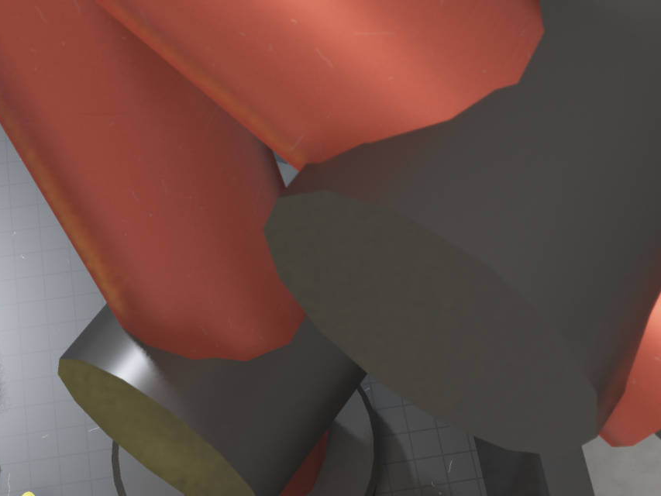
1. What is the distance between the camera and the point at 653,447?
174.3 cm
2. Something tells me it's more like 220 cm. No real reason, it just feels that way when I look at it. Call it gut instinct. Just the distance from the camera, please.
174.3 cm
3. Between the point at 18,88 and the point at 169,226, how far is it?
7.7 cm
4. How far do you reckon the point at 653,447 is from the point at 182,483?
124.7 cm
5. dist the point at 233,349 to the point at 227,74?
19.6 cm
